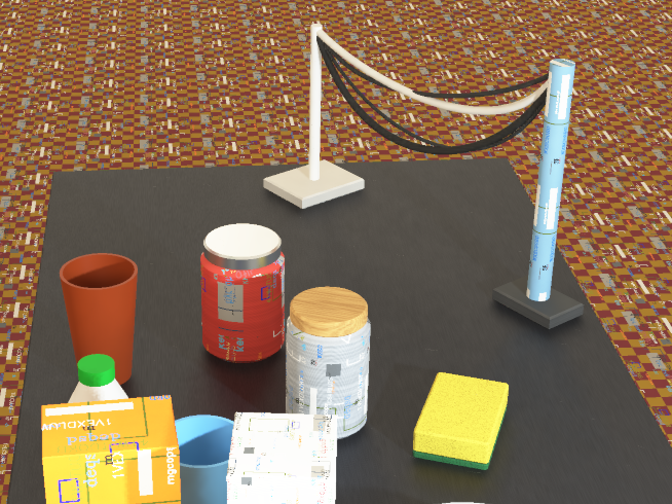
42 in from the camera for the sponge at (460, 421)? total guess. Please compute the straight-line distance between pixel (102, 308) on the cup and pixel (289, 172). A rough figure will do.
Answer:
21 in
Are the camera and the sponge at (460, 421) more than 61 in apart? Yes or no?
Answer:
no
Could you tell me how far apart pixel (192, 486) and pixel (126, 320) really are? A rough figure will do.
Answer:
12 in
